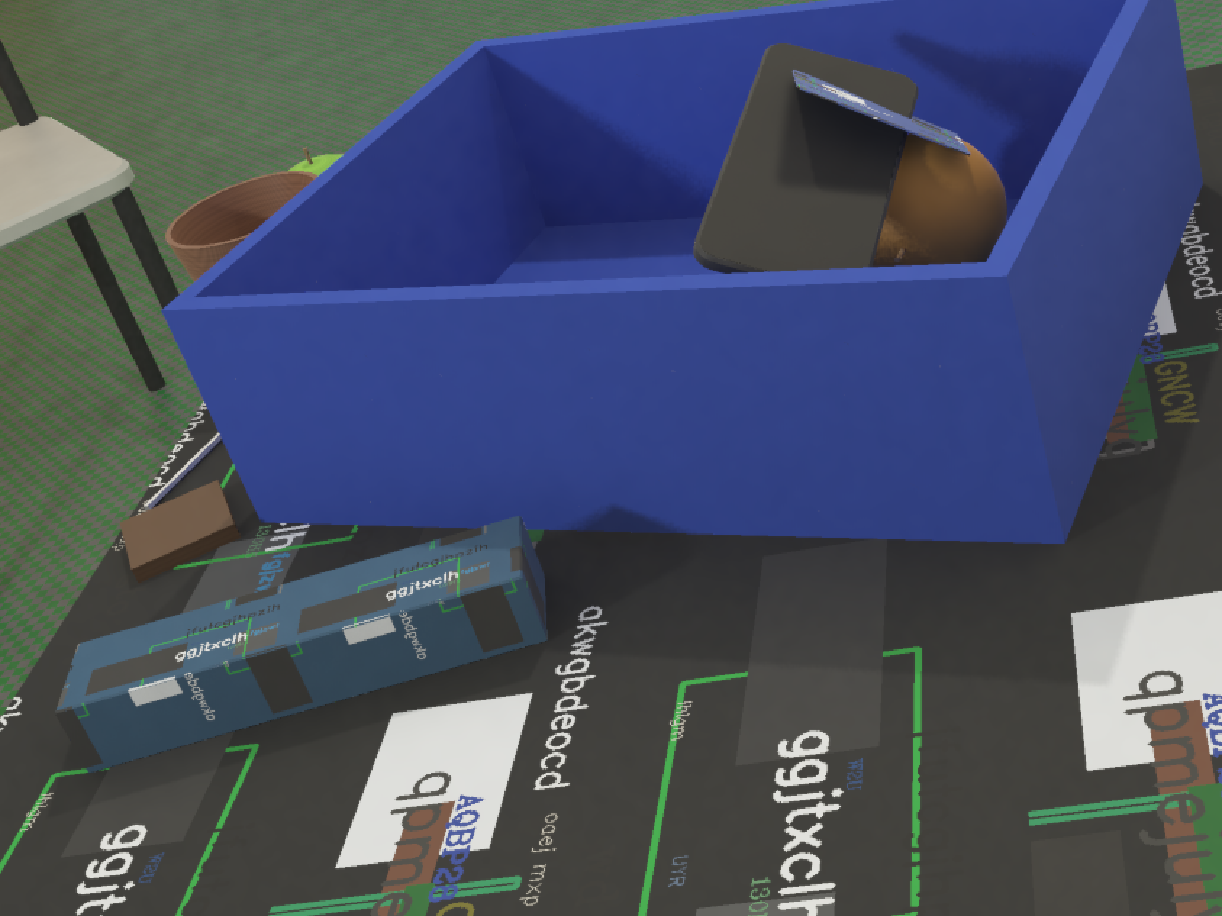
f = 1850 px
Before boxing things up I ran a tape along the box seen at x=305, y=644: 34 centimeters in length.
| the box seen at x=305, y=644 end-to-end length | 34 centimeters |
